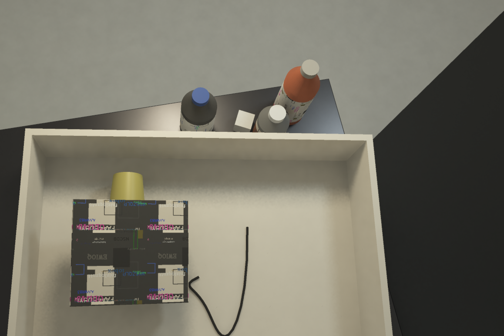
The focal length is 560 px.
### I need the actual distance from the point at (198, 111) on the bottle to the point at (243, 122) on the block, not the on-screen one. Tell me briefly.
Estimated: 12.9 centimetres.

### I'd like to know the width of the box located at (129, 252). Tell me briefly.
It measures about 18.4 centimetres.

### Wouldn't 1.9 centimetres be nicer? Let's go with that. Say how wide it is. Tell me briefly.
About 18.4 centimetres.

